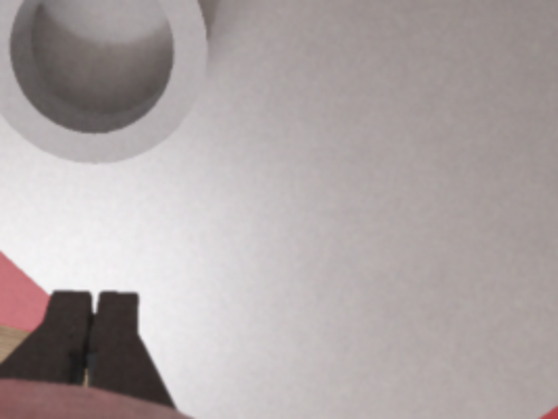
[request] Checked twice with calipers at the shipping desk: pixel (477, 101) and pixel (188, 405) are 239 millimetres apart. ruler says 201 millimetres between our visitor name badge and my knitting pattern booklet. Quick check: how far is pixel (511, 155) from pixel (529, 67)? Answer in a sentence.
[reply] The direct distance between pixel (511, 155) and pixel (529, 67) works out to 46 millimetres.
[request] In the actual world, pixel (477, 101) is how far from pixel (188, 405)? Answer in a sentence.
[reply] Measured point to point, pixel (477, 101) and pixel (188, 405) are 239 millimetres apart.
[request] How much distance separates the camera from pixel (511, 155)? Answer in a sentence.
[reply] Along the camera's viewing axis, pixel (511, 155) is 411 millimetres out.
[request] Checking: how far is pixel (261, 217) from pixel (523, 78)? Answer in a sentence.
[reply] The direct distance between pixel (261, 217) and pixel (523, 78) works out to 150 millimetres.
